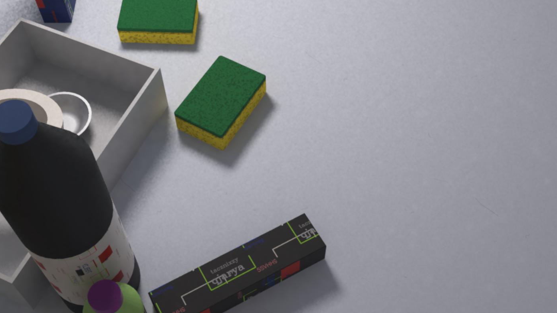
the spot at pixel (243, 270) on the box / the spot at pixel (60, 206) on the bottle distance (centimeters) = 25
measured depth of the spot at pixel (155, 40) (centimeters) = 96
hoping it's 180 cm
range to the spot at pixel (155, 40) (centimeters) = 96
